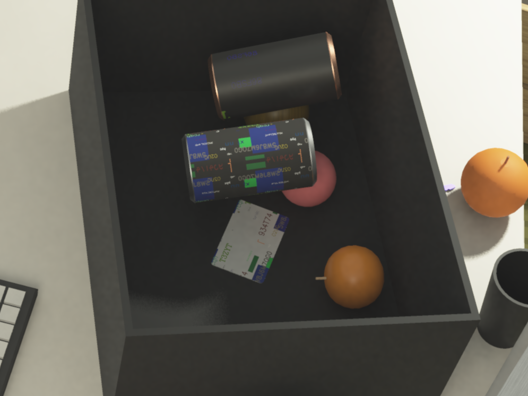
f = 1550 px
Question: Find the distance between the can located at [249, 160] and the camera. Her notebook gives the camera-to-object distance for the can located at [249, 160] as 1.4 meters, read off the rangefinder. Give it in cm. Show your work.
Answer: Distance ≈ 140.0 cm (given)
So the depth is 140.0 cm.
